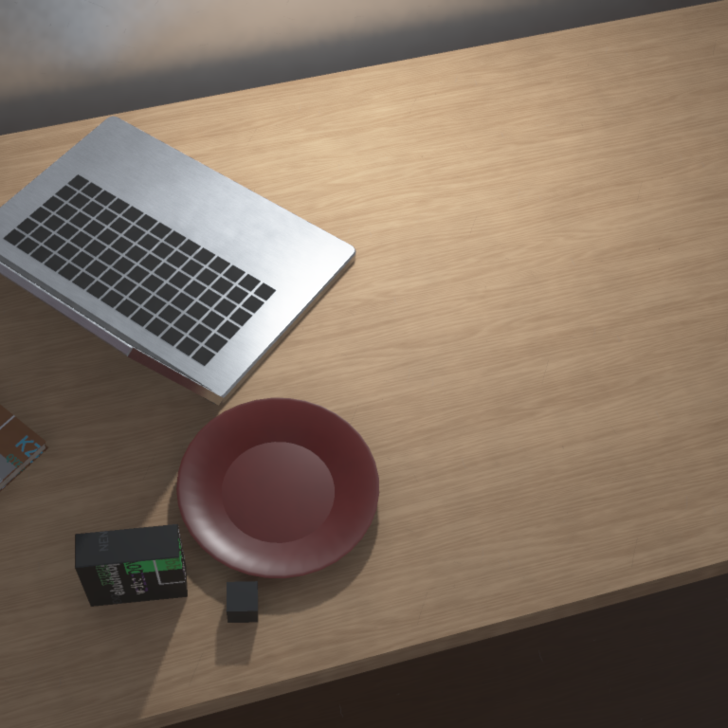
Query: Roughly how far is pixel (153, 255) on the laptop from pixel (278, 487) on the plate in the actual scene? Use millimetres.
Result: 285 mm
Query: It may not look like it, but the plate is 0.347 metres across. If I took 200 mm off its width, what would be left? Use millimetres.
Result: 147 mm
